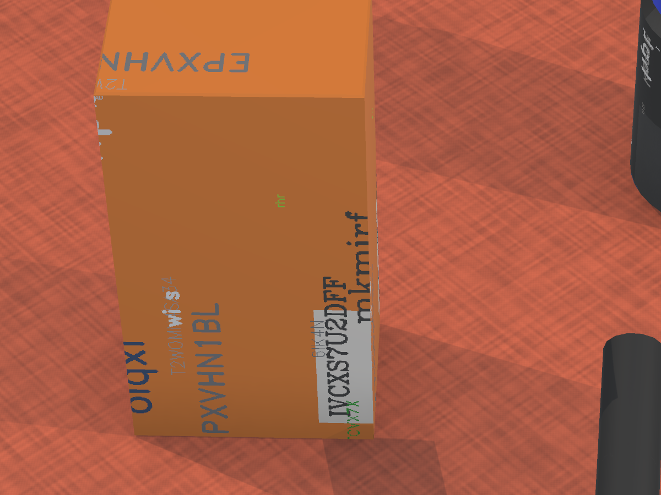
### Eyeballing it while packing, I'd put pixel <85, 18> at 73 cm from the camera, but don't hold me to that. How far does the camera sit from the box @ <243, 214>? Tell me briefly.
92.2 cm from the camera.

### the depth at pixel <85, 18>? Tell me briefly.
119.2 cm from the camera.

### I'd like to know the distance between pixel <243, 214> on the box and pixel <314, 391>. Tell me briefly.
About 9.3 cm.

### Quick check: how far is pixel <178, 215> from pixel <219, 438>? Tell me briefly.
Somewhere around 11.6 cm.

